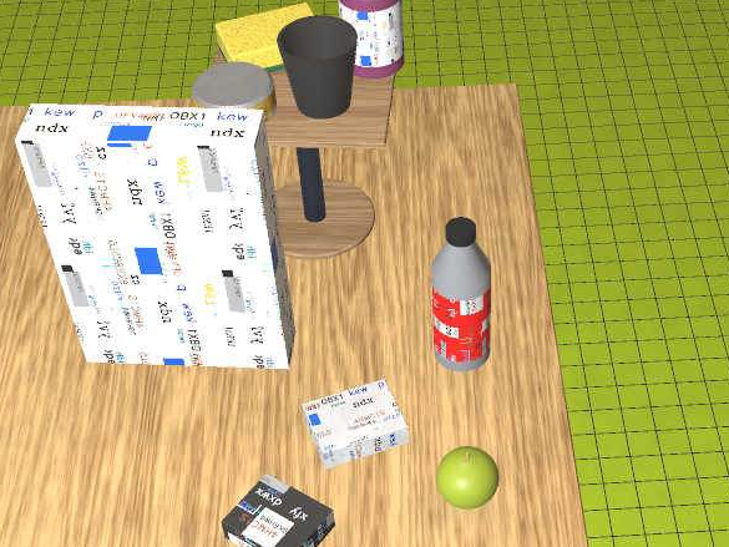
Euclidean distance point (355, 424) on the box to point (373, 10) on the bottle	0.43 metres
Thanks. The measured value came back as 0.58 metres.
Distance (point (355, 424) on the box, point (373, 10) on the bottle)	0.58 metres
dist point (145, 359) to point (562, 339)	1.38 metres
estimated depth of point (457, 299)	1.76 metres
